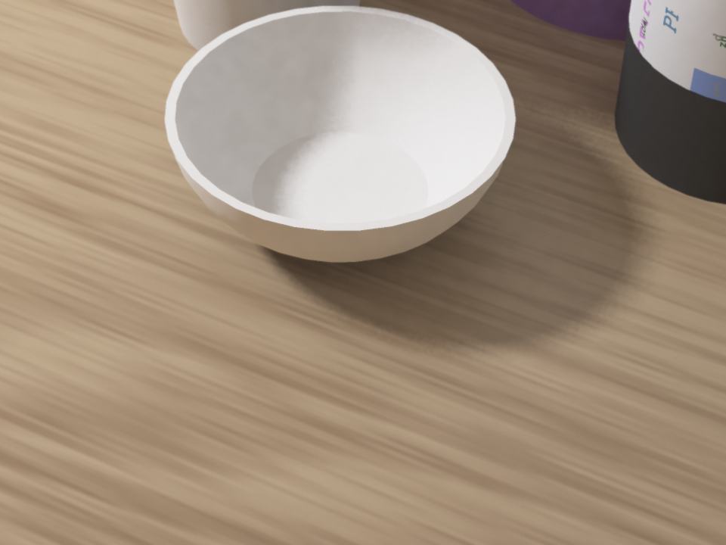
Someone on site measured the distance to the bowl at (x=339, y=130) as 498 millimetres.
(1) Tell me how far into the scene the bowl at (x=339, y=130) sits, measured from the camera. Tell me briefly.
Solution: The camera is 498 millimetres from the bowl at (x=339, y=130).
